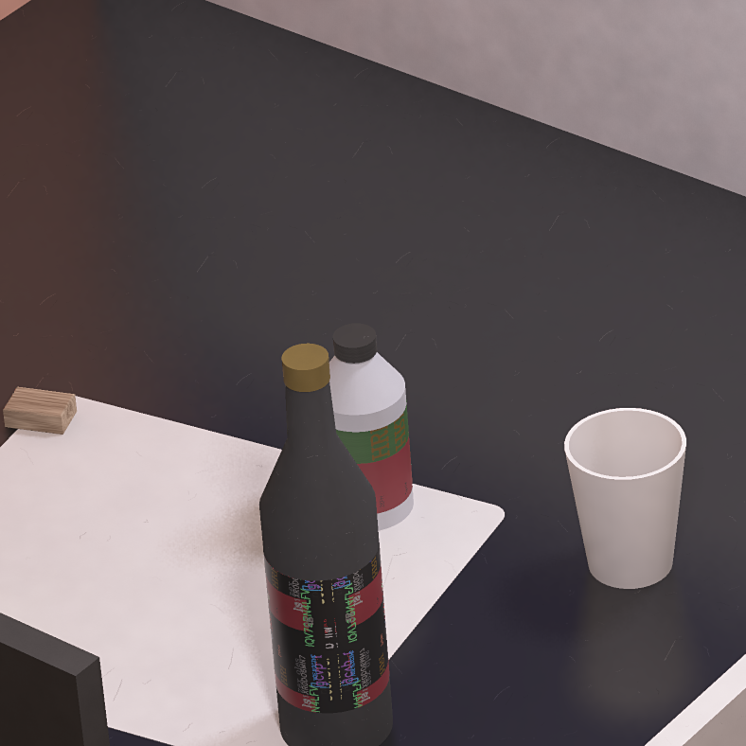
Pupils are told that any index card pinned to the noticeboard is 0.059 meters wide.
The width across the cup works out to 0.07 meters.
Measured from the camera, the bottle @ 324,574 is 3.45 meters away.
